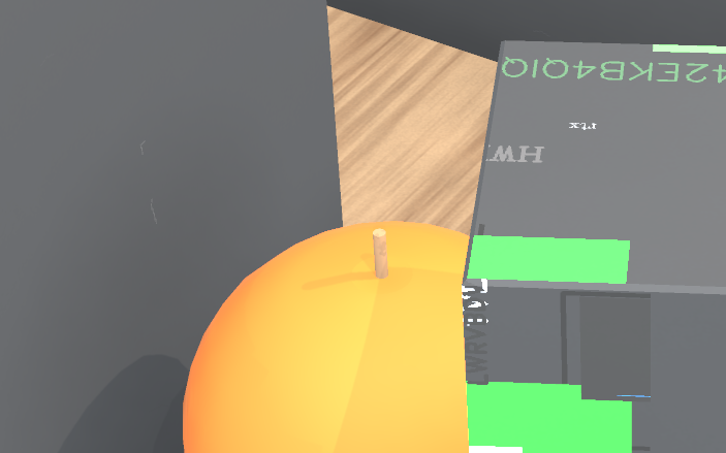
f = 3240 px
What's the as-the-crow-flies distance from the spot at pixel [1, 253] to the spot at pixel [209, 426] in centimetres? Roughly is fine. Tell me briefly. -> Straight line: 5 cm.
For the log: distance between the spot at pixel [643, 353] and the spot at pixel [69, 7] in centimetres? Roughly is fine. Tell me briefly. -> Estimated: 17 cm.
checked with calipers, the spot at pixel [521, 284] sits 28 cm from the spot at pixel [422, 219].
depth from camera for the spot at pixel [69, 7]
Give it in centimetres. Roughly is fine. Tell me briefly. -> The depth is 60 cm.
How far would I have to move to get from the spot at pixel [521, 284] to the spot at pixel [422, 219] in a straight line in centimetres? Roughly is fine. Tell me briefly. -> It's 28 cm.
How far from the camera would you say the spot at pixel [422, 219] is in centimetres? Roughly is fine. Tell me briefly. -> 75 cm from the camera.
